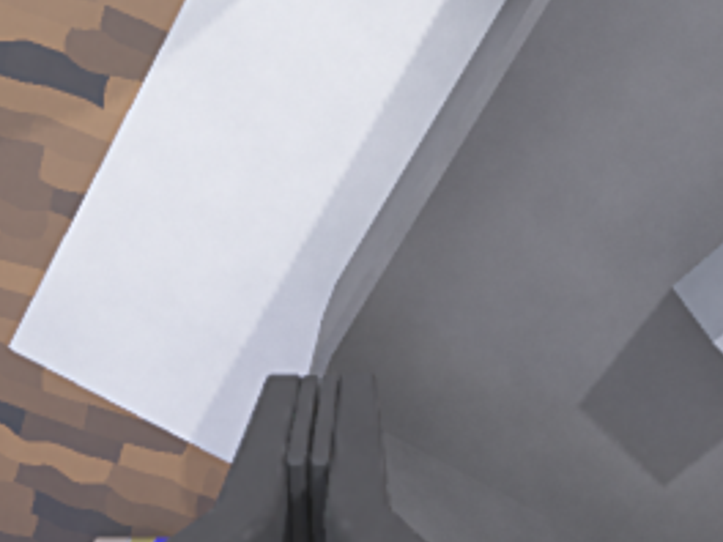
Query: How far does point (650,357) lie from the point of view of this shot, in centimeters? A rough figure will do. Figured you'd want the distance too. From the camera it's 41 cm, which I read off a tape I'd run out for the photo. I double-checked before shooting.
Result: 41
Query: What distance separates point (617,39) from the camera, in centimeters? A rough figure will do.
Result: 36
